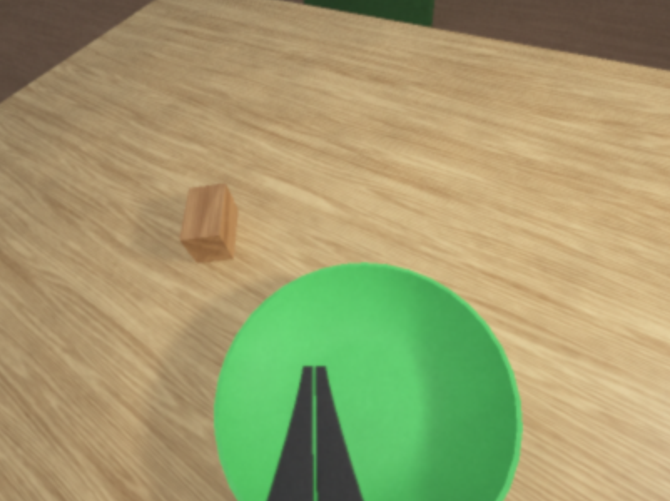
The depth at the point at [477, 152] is 0.395 m.
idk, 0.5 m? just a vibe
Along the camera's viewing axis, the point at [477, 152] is 0.395 m out.
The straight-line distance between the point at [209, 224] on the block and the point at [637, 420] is 0.343 m.
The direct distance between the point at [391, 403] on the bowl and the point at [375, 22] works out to 0.529 m.
